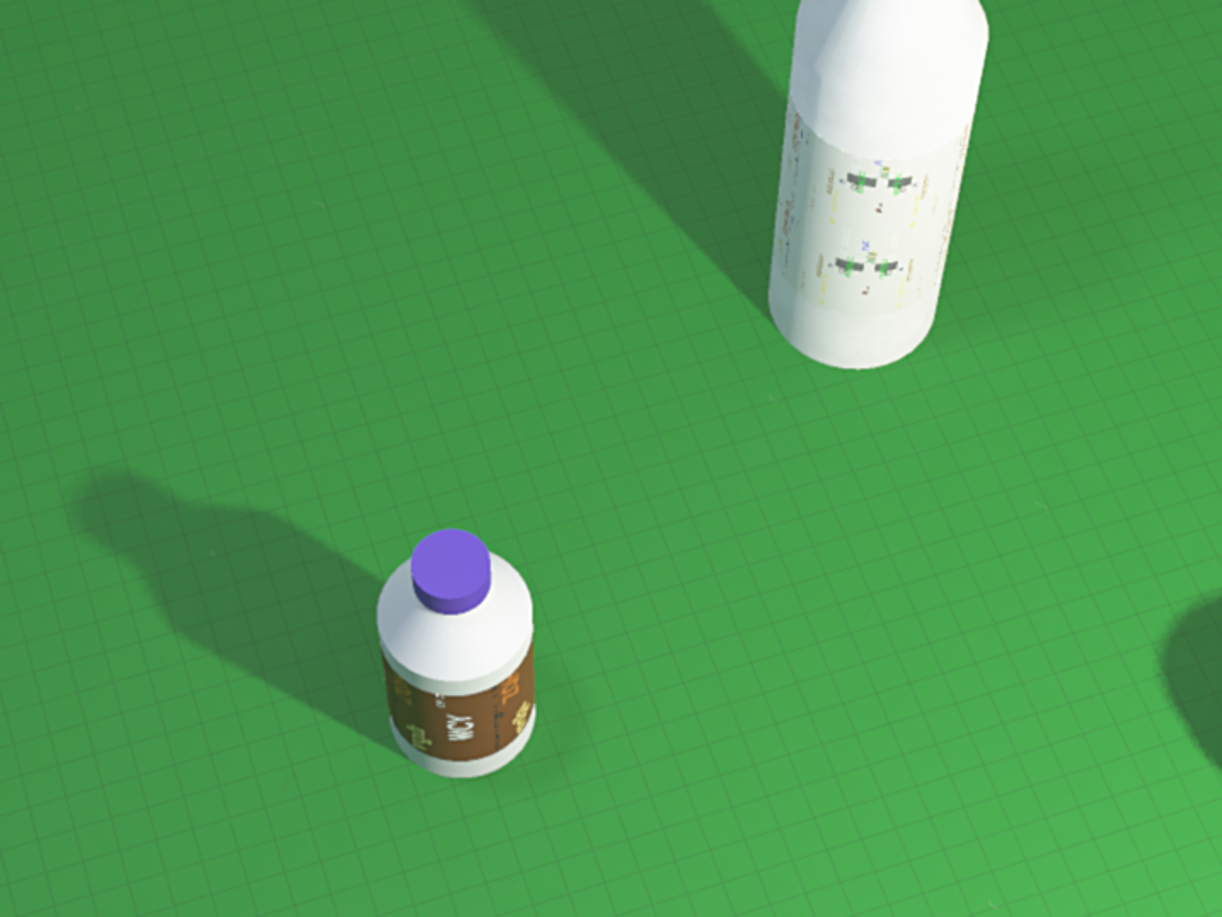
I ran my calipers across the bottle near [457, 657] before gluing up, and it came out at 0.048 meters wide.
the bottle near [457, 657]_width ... 0.048 meters.
